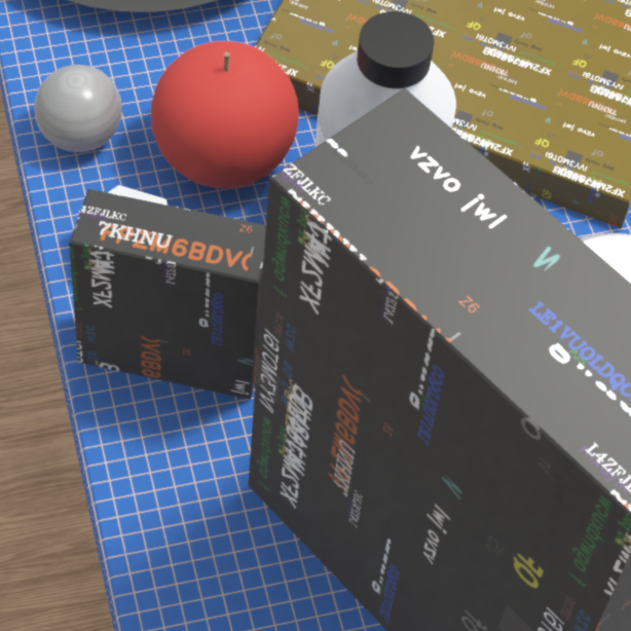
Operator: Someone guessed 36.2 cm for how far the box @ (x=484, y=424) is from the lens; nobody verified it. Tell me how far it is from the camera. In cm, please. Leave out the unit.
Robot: 57.2
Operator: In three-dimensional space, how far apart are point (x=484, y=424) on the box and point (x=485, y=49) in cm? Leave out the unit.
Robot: 34.4
